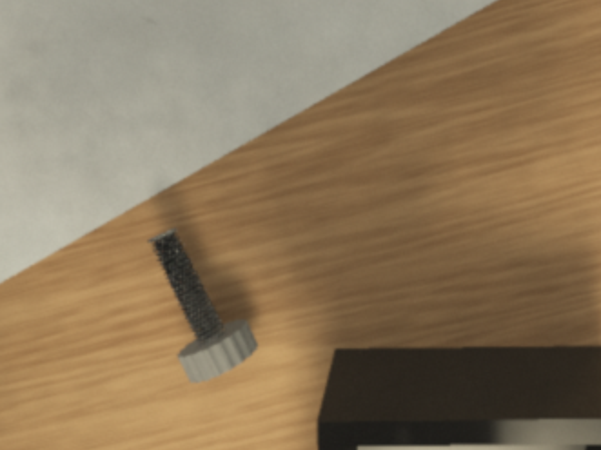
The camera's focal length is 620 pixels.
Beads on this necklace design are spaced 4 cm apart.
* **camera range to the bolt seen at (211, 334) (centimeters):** 16
